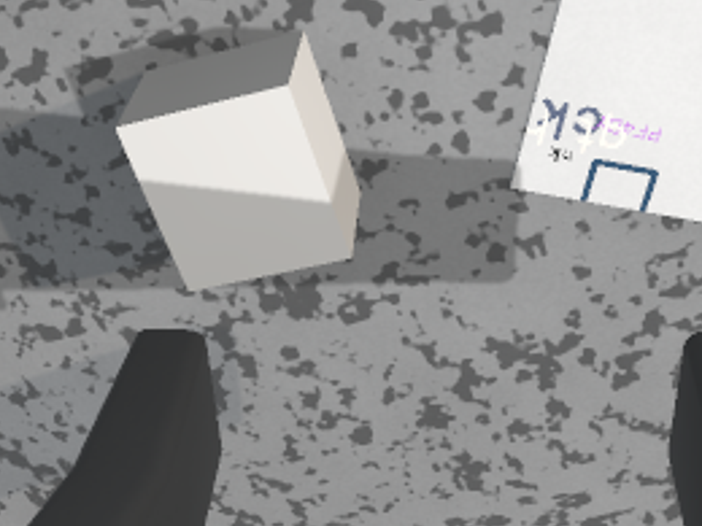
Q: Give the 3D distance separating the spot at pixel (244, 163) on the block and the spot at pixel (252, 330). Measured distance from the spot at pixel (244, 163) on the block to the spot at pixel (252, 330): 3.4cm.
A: 3.4cm
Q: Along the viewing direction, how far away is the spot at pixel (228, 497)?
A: 16.1cm
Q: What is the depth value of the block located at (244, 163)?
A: 11.4cm
